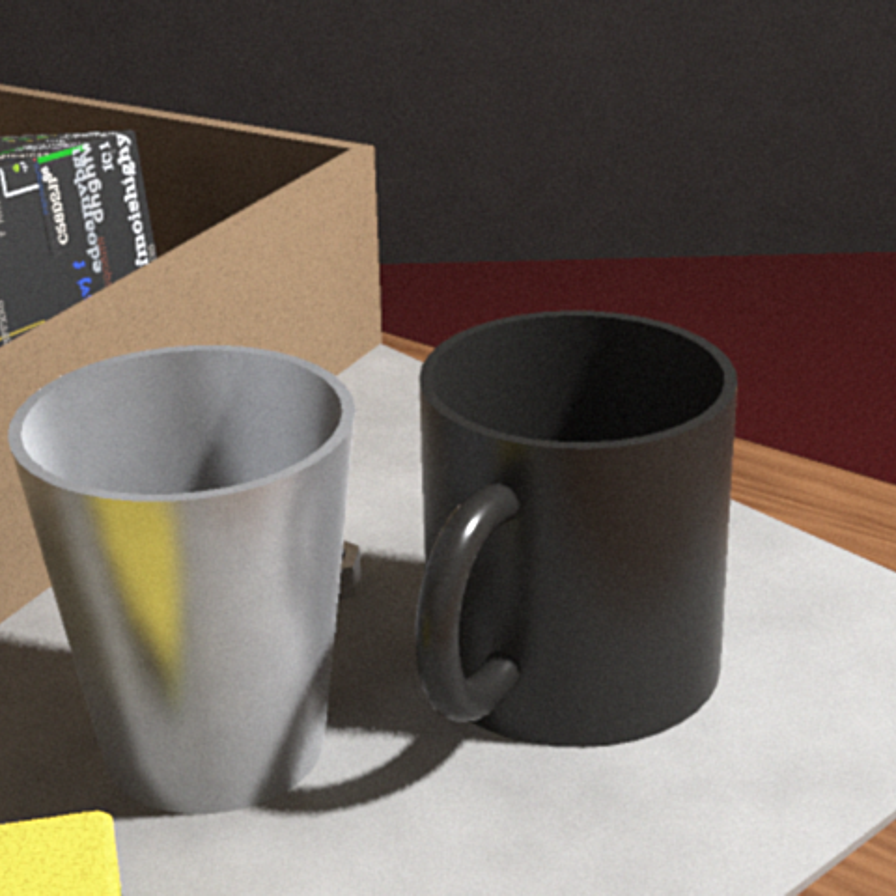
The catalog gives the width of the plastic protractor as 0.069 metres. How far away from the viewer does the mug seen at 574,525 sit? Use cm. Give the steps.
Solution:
Real size ≈ 7.5 cm
Opposite edges: (424, 527), (726, 532)
Apparent size = √((726 - 424)² + (532 - 527)²) = 302 px
Focal length ≈ 1890 px
Depth = focal length × real size / apparent size = 1890 × 7.5 / 302 = 46.9 cm
